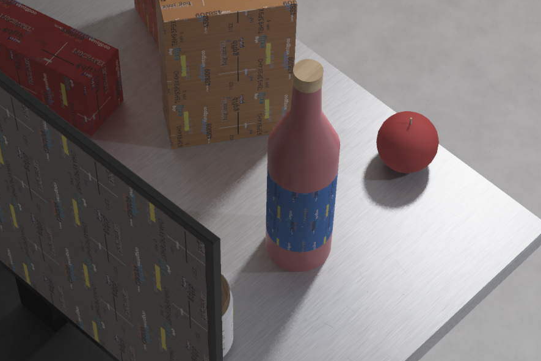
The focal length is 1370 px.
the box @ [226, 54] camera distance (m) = 1.55
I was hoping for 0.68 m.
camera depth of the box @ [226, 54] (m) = 1.55
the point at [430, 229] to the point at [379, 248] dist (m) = 0.07
